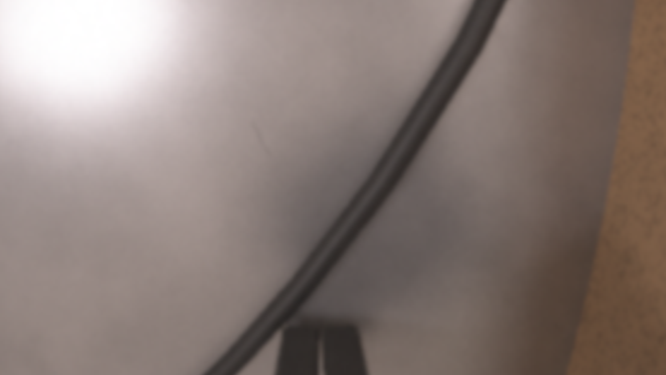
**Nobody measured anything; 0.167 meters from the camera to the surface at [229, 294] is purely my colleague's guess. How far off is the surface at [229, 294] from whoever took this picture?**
0.16 meters

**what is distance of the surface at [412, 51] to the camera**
0.137 meters

